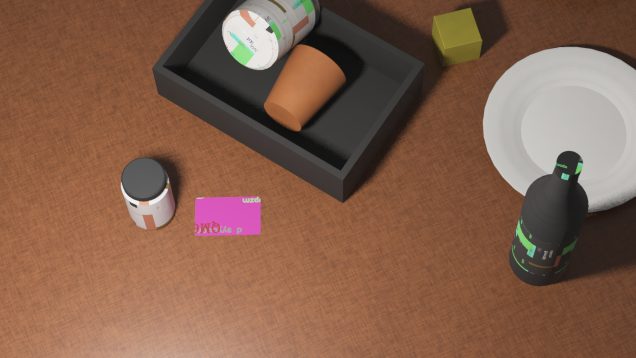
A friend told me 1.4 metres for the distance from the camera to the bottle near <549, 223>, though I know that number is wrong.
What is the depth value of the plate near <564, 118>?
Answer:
The plate near <564, 118> is at a depth of 2.07 metres.
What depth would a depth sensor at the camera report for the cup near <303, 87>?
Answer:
In camera coordinates, the cup near <303, 87> has a depth of 2.01 metres.
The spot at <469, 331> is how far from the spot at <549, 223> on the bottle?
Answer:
A string stretched from the spot at <549, 223> on the bottle to the spot at <469, 331> would measure 0.22 metres.
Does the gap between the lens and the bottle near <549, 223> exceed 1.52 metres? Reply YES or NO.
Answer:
YES
